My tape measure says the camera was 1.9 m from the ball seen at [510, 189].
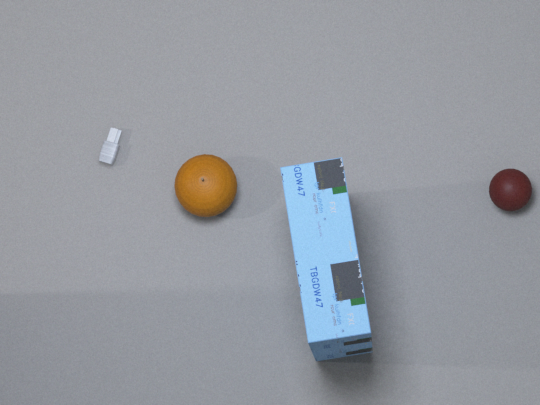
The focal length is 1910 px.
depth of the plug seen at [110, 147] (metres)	2
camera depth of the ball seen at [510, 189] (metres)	1.9
